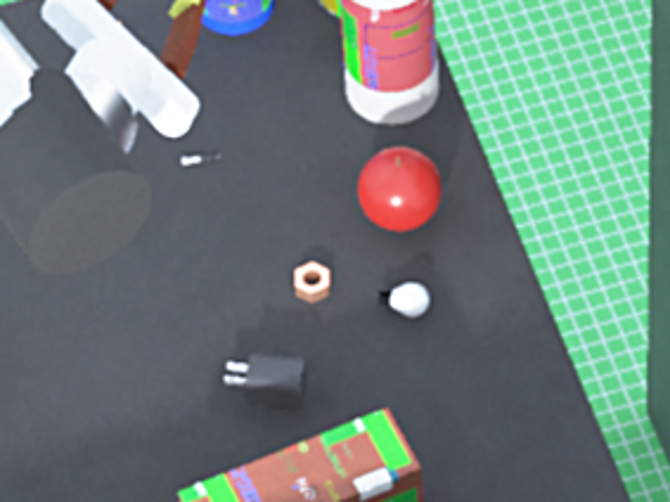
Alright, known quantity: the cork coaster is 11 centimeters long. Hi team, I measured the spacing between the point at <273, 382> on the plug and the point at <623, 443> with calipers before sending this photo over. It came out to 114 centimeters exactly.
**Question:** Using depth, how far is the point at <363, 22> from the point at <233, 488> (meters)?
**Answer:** 0.43

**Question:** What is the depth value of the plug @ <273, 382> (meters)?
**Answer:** 3.48

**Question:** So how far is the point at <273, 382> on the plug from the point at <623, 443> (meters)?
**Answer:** 1.14

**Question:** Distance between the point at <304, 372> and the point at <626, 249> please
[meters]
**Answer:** 1.26

